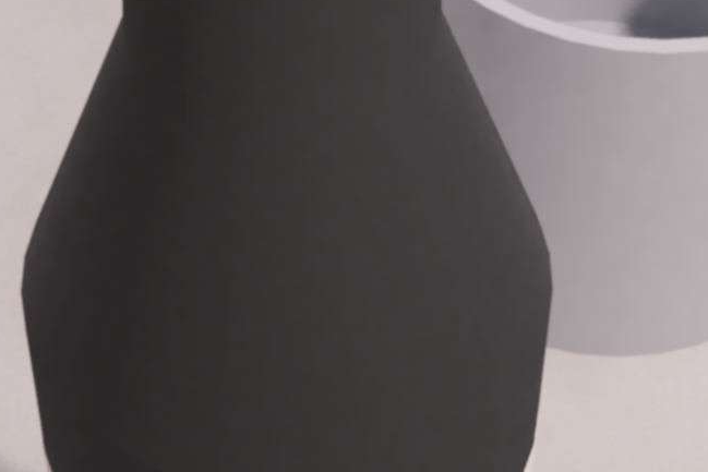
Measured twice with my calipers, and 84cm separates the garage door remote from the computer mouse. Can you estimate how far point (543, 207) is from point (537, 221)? 13.9cm
